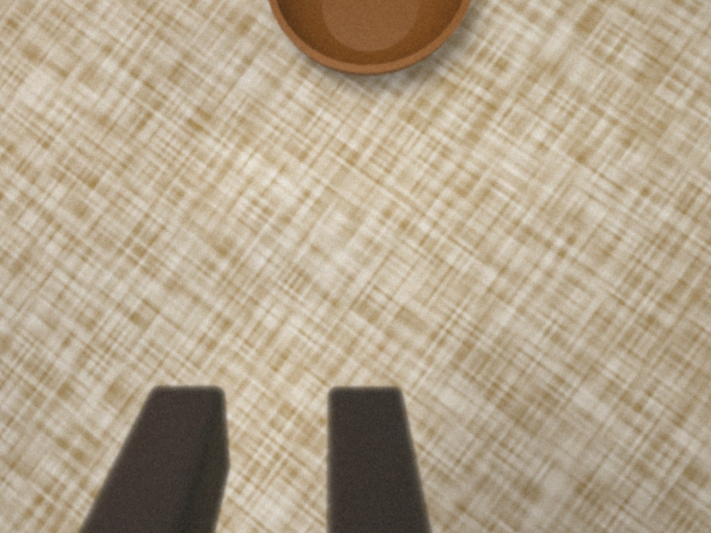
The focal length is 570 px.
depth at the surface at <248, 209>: 24.1cm
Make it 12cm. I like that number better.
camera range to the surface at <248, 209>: 24.1cm
